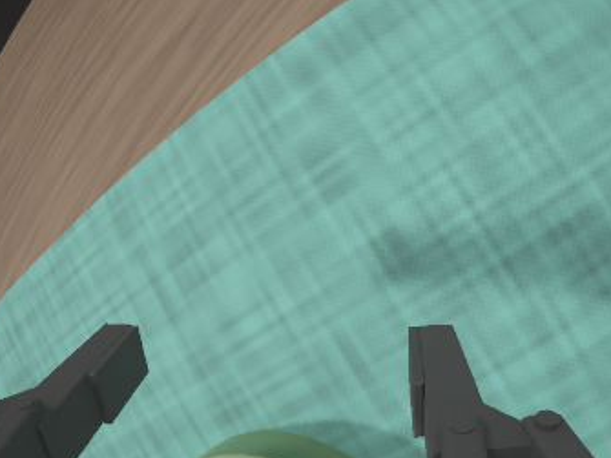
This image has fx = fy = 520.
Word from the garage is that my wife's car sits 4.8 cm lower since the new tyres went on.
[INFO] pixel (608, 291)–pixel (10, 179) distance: 27.4 cm.
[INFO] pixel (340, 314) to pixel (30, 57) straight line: 20.7 cm.
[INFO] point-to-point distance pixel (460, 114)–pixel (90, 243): 16.4 cm.
